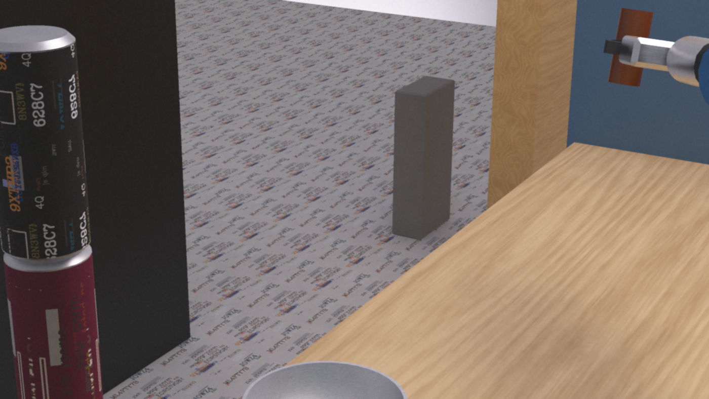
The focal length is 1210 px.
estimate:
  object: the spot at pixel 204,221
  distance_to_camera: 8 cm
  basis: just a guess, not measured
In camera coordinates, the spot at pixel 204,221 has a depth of 340.7 cm.
